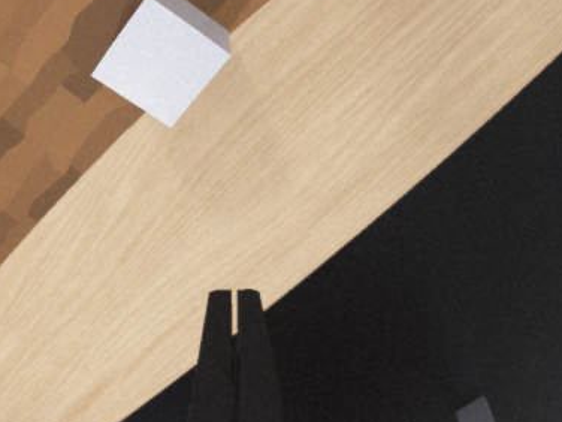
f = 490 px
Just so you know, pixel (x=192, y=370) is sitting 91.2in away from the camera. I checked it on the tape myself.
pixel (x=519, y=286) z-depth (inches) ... 88.5
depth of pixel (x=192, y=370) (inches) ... 91.2
